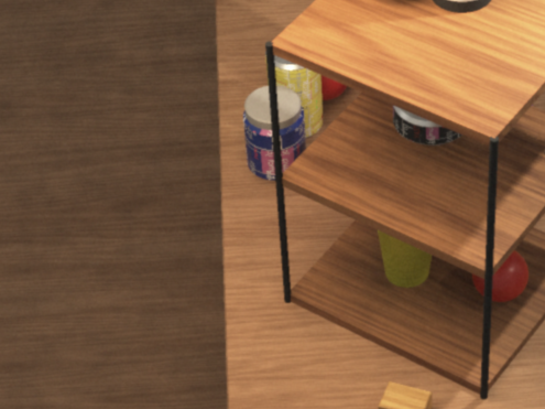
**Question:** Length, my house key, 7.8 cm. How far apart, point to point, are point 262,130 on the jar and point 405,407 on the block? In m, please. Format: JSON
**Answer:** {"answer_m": 0.42}

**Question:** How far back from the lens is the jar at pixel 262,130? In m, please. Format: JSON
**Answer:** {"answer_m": 2.25}

